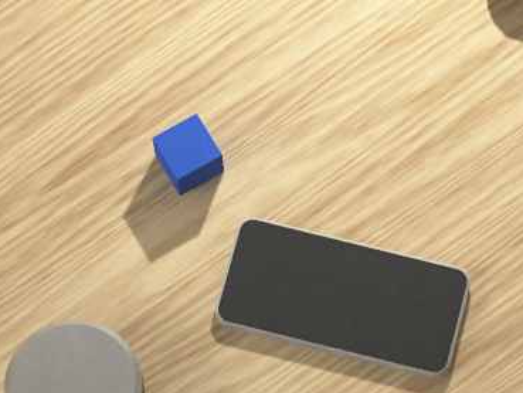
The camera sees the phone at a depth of 1.73 meters.
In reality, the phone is 0.07 meters wide.
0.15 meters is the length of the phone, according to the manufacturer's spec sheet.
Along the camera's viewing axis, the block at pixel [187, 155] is 1.72 meters out.
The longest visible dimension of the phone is 0.15 meters.
